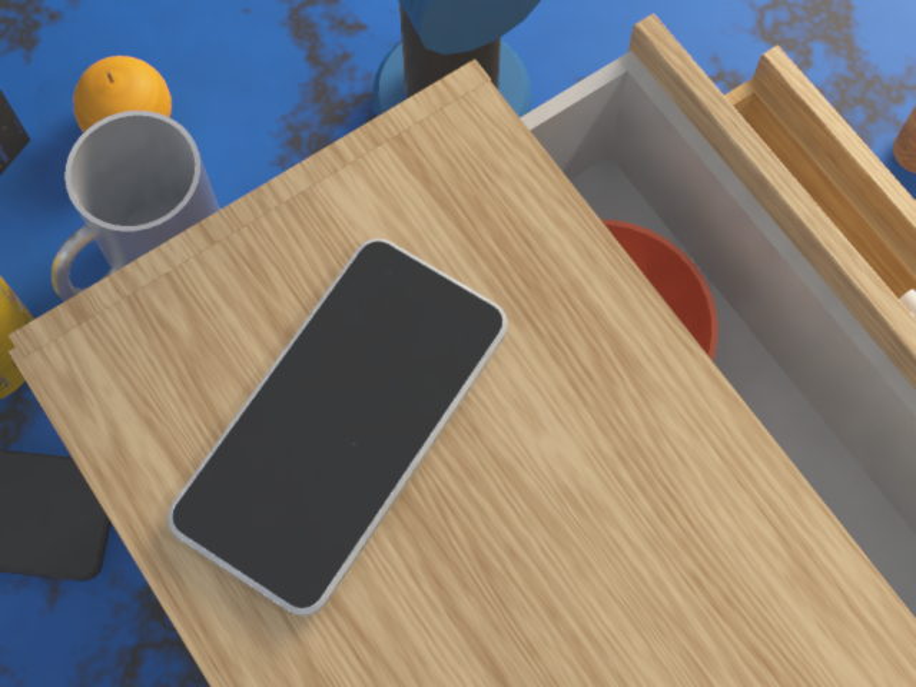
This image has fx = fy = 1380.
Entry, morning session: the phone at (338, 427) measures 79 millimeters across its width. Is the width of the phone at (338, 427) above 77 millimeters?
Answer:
yes
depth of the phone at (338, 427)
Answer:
approximately 603 millimeters
